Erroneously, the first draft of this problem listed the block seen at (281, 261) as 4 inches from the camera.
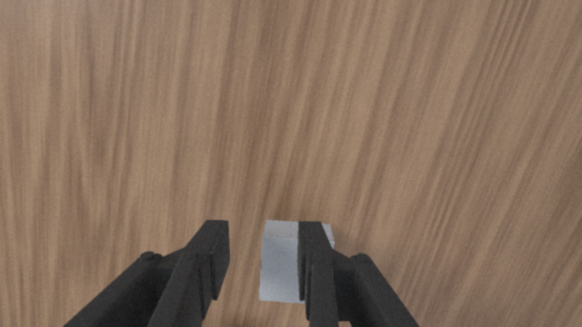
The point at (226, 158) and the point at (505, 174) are 6 inches apart.
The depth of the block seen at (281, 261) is 6 inches.
